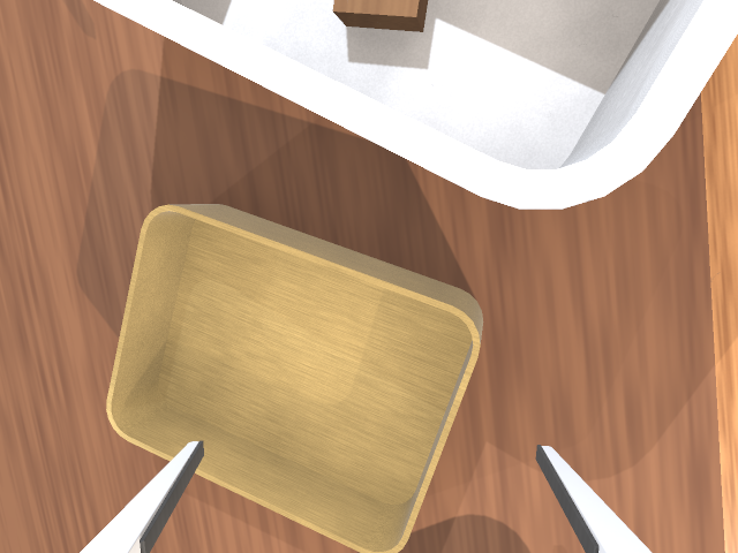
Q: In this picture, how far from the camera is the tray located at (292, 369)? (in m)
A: 0.212 m
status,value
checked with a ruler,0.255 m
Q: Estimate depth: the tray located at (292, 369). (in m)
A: 0.255 m
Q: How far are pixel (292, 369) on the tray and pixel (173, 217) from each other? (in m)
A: 0.095 m
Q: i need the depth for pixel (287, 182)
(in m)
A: 0.244 m
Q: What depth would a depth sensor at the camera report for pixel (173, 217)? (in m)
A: 0.235 m
